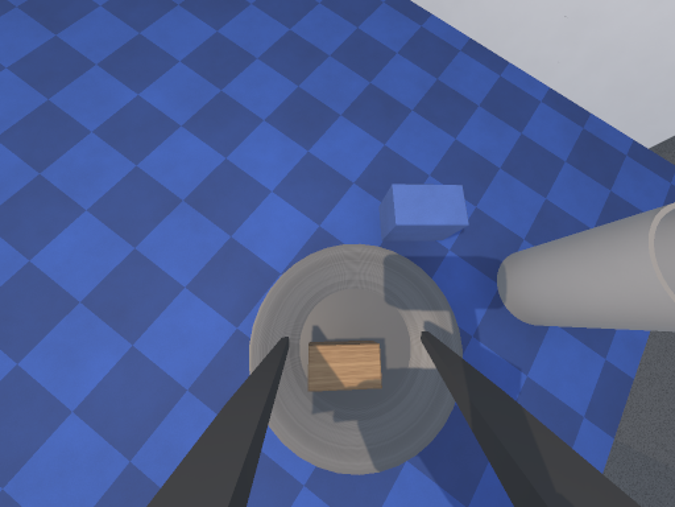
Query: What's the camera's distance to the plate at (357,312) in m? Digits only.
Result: 0.21
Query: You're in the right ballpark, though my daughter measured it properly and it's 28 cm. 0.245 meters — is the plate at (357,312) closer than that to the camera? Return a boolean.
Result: False
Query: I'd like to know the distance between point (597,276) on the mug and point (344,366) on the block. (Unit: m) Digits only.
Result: 0.219
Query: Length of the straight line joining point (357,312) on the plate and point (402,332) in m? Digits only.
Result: 0.054
